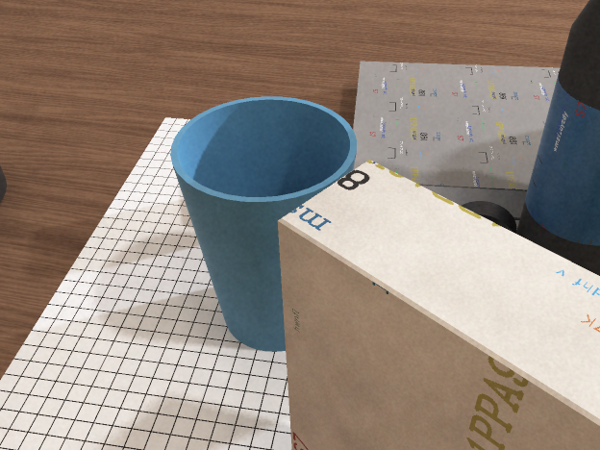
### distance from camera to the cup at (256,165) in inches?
12.8

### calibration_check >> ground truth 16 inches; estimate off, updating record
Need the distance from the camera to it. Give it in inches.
16

